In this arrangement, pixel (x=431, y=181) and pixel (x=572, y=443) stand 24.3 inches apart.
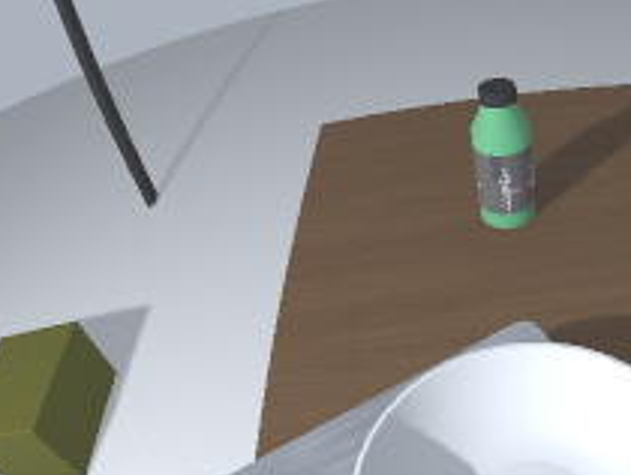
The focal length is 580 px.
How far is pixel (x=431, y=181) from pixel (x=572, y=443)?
24.3 inches.
